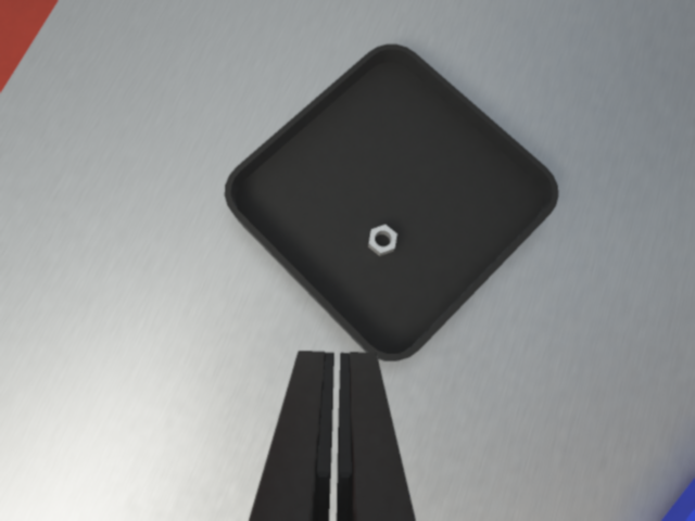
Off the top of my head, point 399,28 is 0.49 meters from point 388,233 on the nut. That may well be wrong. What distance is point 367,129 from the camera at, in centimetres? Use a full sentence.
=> The depth at point 367,129 is 31.9cm.
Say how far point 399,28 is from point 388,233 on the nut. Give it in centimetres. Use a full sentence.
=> A straight line from point 388,233 on the nut to point 399,28 would be 15.6cm long.
